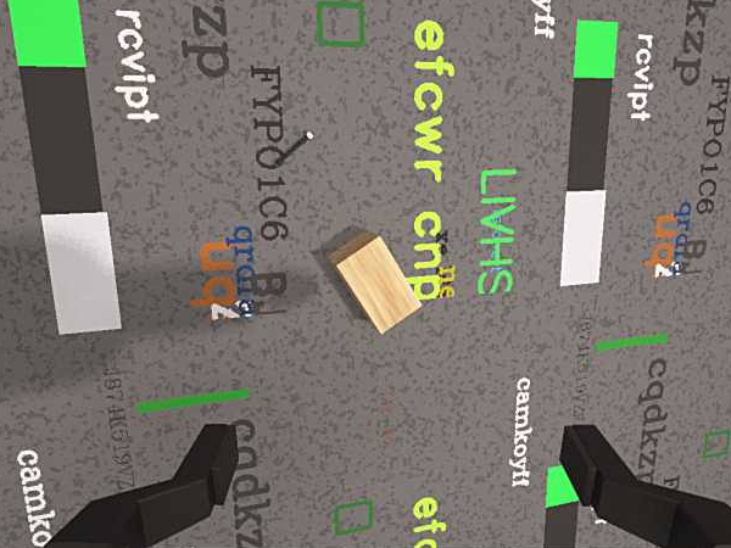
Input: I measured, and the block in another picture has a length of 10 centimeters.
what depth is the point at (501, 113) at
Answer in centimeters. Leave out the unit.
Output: 30
